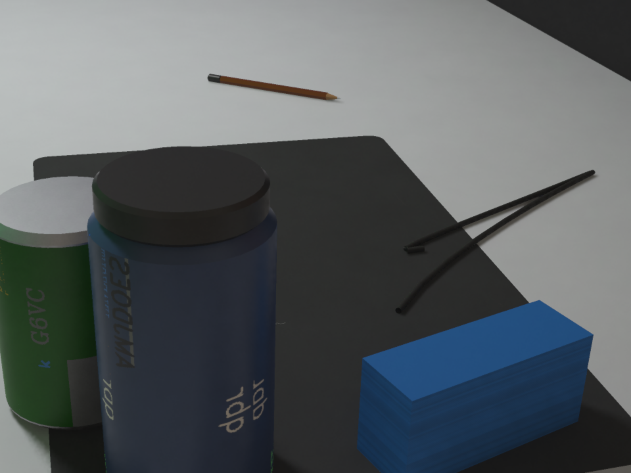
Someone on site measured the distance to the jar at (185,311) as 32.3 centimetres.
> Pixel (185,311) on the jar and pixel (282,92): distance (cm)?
It comes to 49.9 cm.
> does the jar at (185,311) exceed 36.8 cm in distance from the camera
no
